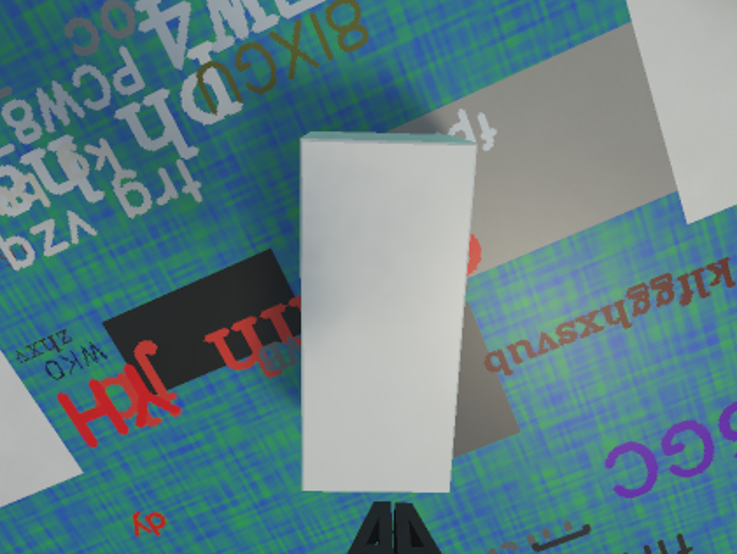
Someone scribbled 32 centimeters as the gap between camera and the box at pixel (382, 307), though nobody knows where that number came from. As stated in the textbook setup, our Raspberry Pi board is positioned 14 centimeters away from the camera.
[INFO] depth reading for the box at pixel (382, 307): 19.5 centimeters
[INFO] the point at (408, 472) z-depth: 21.3 centimeters
